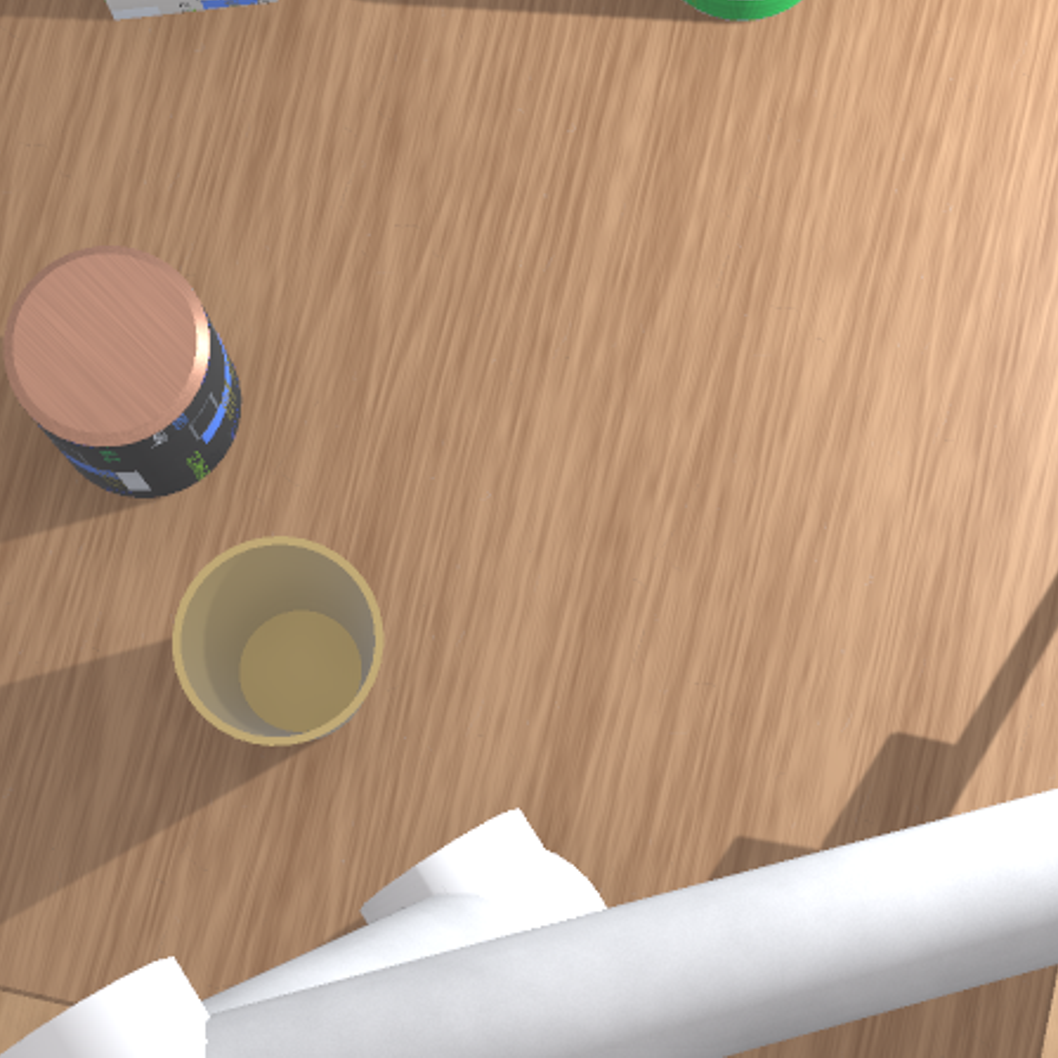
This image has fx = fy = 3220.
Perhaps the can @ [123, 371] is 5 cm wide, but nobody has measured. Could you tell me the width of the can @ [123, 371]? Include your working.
Distance ≈ 115.1 cm
Opposite edges: (45, 432), (203, 313)
Apparent span = √((203 - 45)² + (432 - 313)²) = 198 px
Actual span = distance × apparent span / focal length = 115.1 × 198 / 3220 = 7.1 cm
